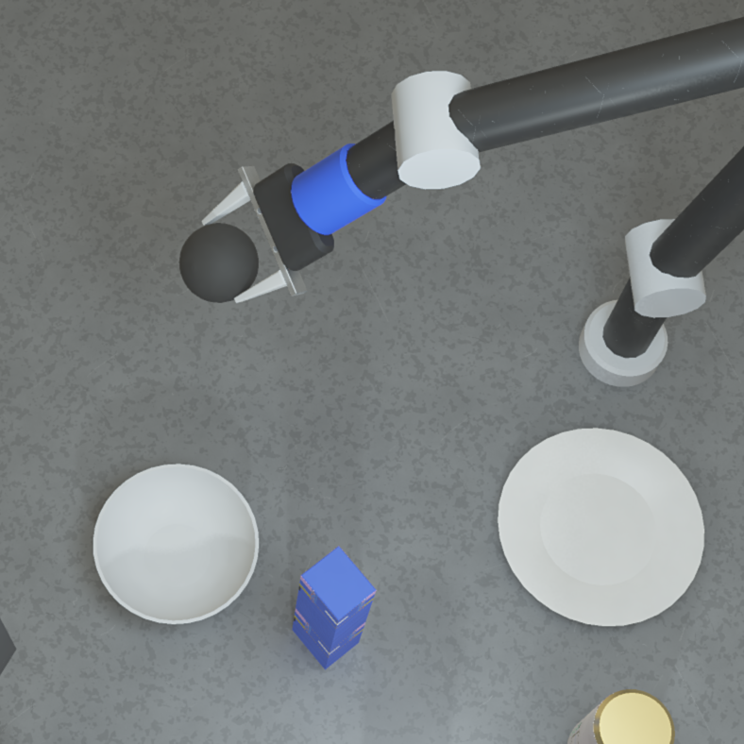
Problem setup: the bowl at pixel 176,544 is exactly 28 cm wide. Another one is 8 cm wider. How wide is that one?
36 cm
